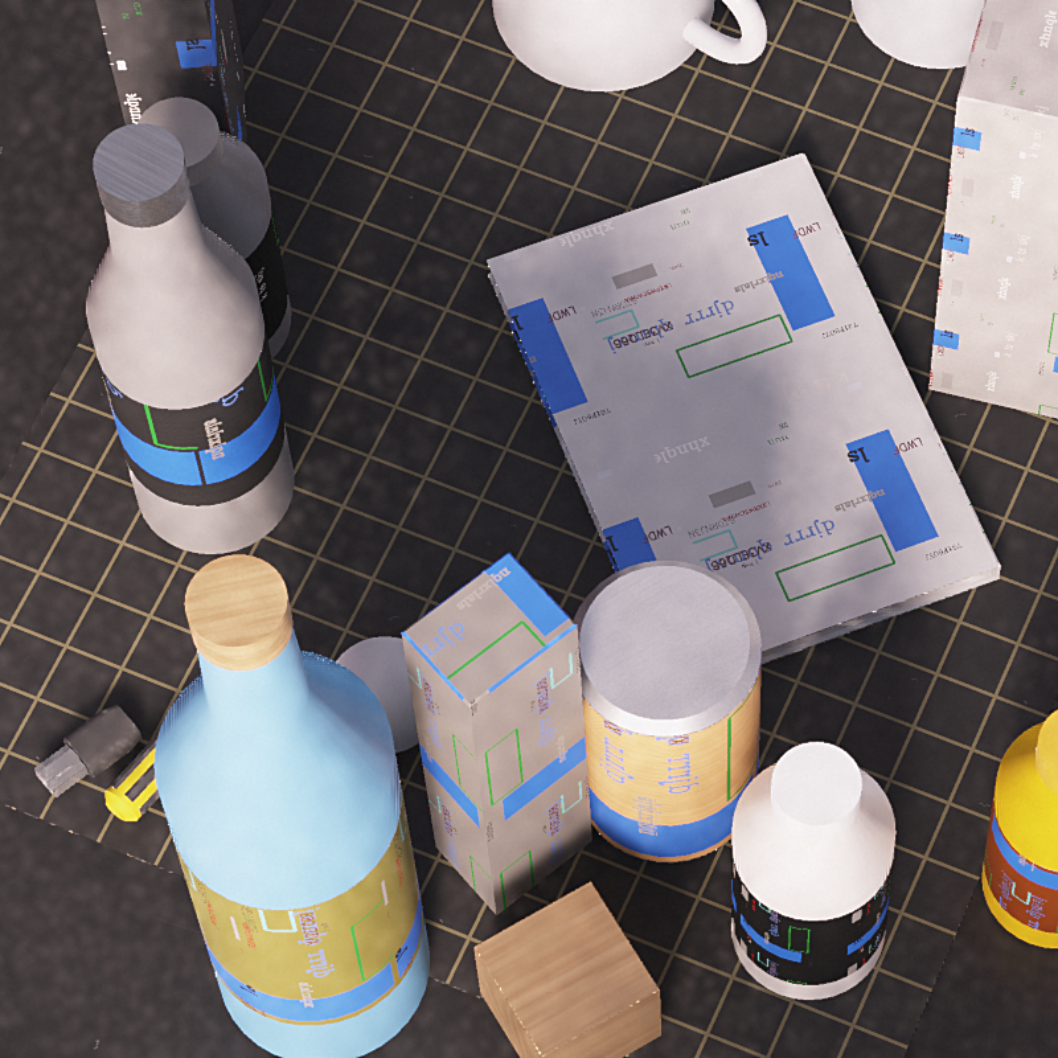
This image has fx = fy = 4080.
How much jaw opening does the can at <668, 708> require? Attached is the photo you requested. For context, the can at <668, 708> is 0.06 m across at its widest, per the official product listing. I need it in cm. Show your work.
Actual span = 6.0 cm (as stated)
Answer: 6.0 cm
